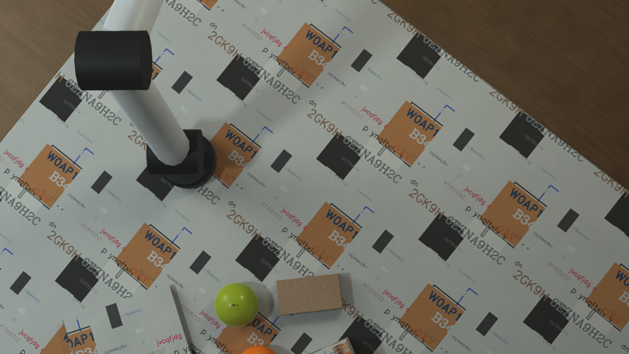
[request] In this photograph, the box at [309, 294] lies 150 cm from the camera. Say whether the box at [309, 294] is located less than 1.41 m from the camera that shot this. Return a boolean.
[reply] false
